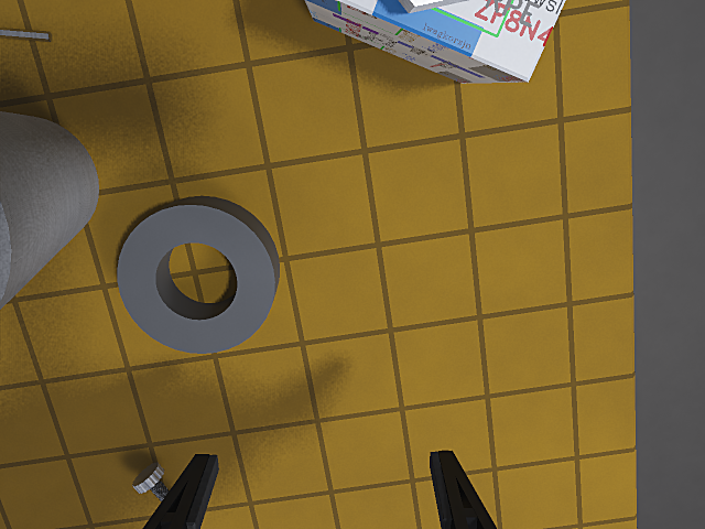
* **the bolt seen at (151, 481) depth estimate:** 0.265 metres
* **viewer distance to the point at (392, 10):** 0.141 metres
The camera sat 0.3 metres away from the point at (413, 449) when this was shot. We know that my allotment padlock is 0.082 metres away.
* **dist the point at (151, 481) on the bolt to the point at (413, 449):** 0.13 metres
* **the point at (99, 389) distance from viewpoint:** 0.287 metres
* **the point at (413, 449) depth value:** 0.3 metres
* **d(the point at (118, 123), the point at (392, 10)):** 0.148 metres
